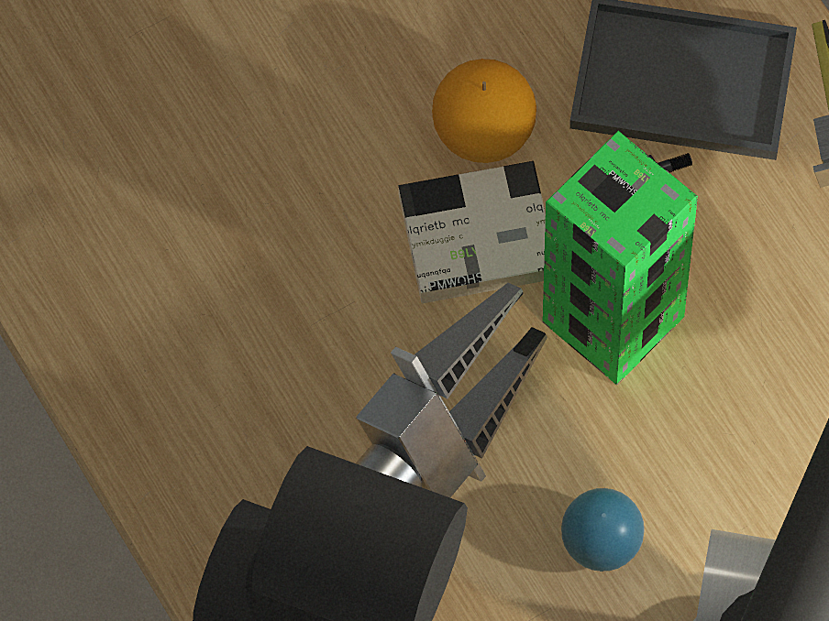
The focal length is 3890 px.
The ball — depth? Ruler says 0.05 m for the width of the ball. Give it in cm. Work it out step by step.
Actual span ≈ 5.0 cm (as stated)
Endpoints: (573, 500), (631, 558)
Span in the image = √((631 - 573)² + (558 - 500)²) = 82 px
Depth = focal length × actual span / span in the image = 3890 × 5.0 / 82 = 237.2 cm
